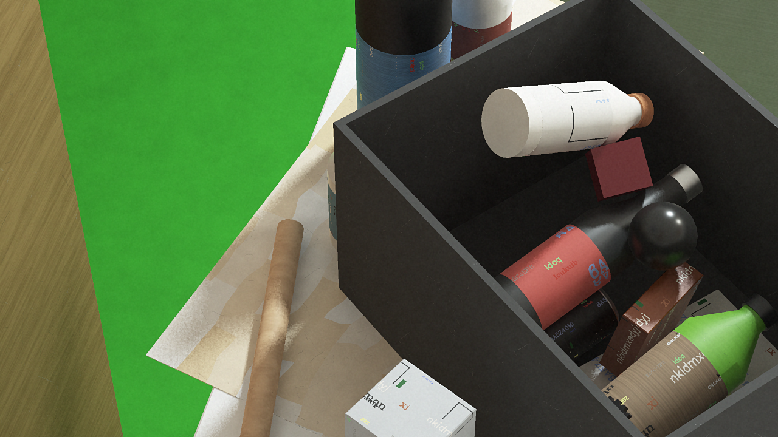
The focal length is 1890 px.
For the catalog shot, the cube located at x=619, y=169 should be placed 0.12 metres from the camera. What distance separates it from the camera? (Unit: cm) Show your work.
Actual span ≈ 4.7 cm
Edges: (591, 176), (646, 161)
Span in pixels = √((646 - 591)² + (176 - 161)²) = 57 px
Depth = focal length × actual span / span in pixels = 1890 × 4.7 / 57 = 155.8 cm
